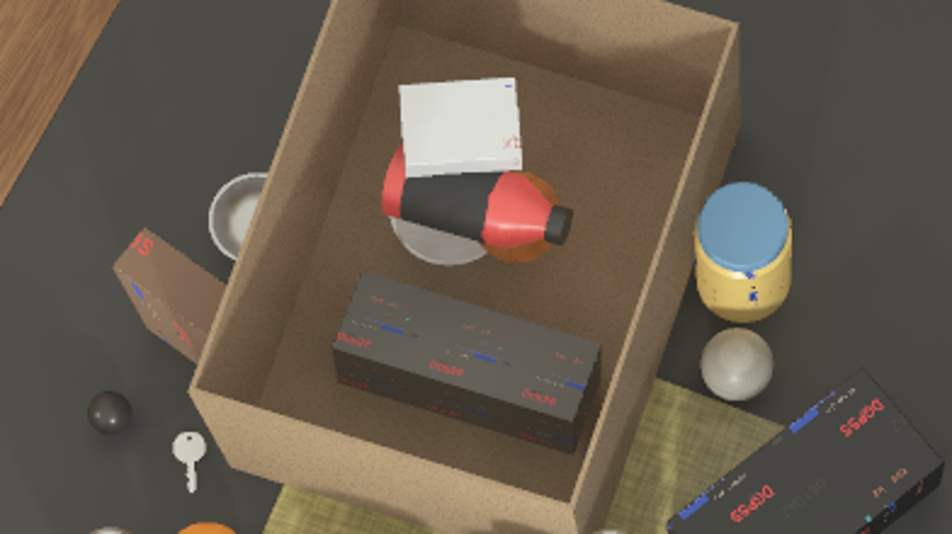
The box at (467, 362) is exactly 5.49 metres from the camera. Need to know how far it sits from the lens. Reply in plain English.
5.49 metres from the camera.
